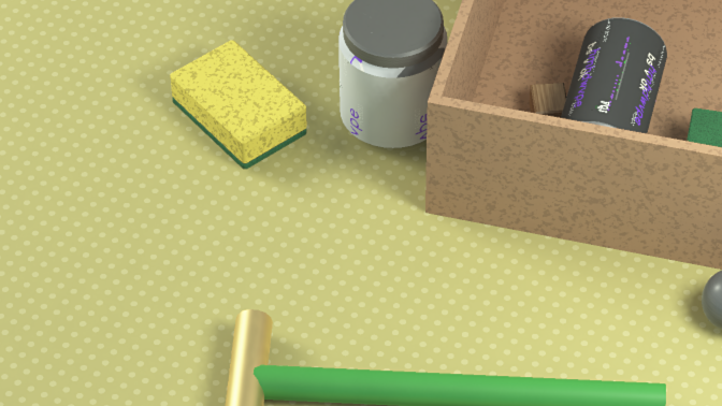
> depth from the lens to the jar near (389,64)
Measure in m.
1.89 m.
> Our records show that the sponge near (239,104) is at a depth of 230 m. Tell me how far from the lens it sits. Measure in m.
It looks closer to 1.95 m, so I'd double-check that 230 m.
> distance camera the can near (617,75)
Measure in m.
1.91 m.
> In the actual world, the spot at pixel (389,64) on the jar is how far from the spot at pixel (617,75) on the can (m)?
0.17 m.
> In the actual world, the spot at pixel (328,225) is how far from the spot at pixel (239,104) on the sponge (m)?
0.12 m.
